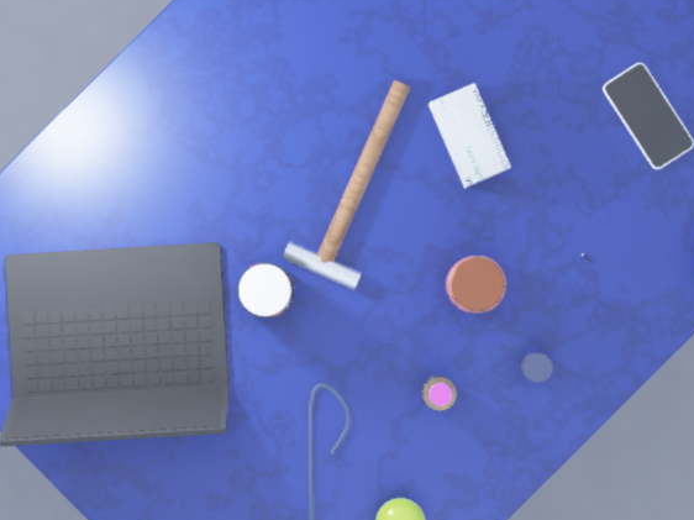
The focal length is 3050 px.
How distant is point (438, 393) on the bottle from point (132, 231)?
0.5 meters
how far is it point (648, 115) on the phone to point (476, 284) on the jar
0.37 meters
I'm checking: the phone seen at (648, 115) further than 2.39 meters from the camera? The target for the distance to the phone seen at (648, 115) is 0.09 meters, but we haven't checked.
yes
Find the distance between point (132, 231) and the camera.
4.29 meters
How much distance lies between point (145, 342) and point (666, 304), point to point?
0.73 meters
